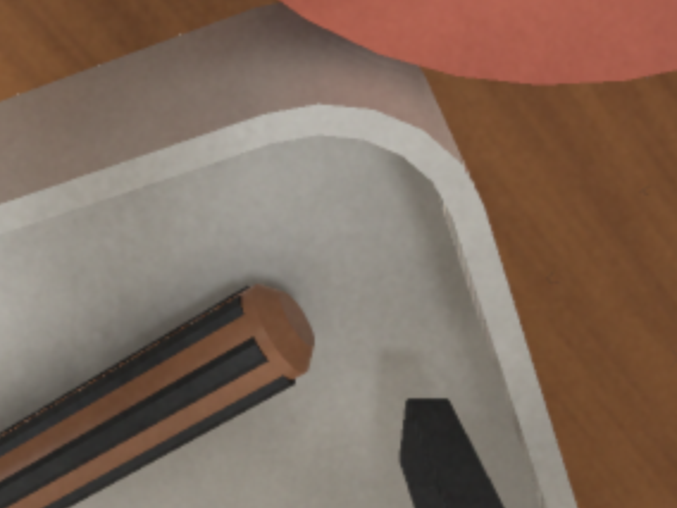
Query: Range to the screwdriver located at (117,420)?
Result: 16.1 cm
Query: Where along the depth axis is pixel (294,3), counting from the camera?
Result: 12.3 cm
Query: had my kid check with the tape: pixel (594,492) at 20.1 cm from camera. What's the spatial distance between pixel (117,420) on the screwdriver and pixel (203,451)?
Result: 2.8 cm
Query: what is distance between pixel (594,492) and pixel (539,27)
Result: 10.2 cm
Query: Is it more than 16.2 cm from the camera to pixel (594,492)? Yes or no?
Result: Yes
